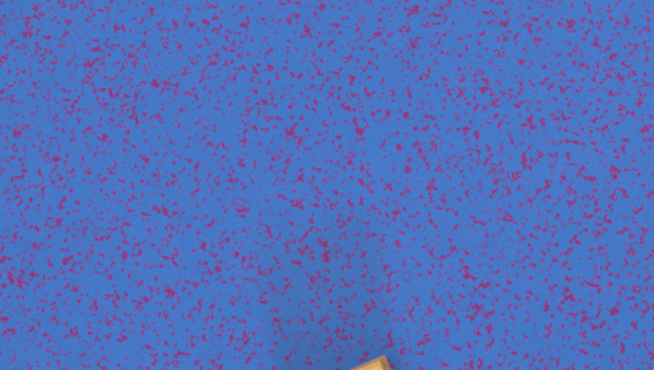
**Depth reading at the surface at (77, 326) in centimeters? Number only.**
31.8

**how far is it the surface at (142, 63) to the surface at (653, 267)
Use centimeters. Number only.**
22.9

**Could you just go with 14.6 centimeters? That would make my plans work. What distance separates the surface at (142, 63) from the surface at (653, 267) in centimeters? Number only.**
22.9

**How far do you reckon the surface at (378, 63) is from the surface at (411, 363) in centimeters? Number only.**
12.4

